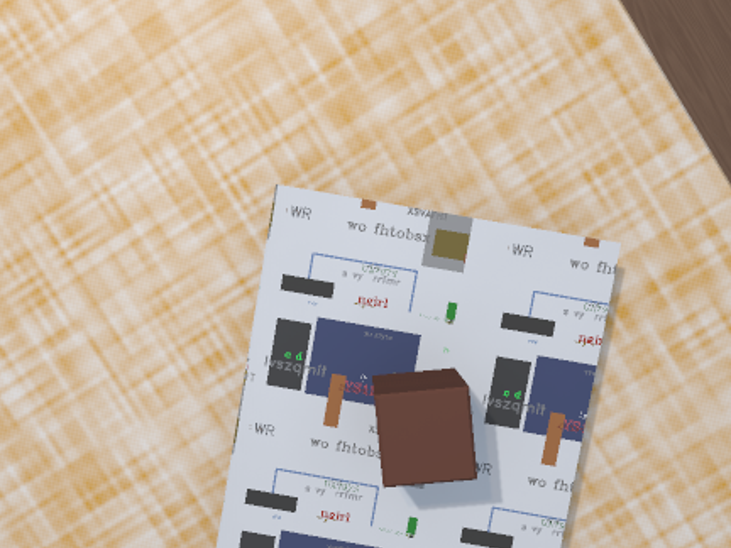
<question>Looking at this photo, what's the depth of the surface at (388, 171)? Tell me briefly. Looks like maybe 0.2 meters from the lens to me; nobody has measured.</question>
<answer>The camera is separated from the surface at (388, 171) by 0.24 meters.</answer>
